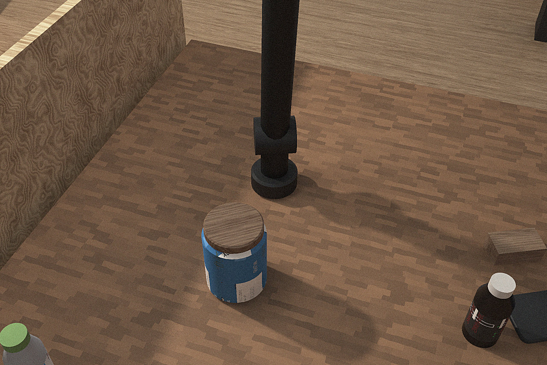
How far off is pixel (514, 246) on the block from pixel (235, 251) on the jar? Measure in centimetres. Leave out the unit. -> 42.3
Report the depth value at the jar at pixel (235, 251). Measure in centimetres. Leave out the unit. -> 77.1
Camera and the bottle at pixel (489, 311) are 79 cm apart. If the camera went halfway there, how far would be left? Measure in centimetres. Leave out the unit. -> 39.5
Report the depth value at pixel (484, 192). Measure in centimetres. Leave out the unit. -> 106.2
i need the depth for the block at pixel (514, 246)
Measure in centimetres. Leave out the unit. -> 93.9
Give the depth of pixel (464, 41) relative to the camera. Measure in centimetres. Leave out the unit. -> 298.8
